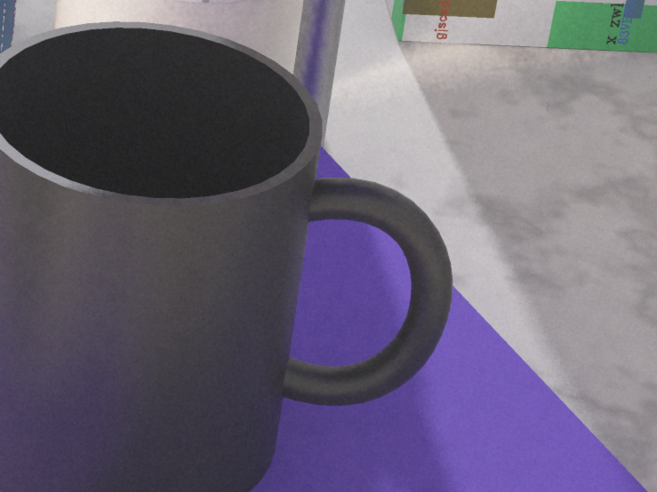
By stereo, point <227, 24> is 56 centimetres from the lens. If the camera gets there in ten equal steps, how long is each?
5.6 centimetres
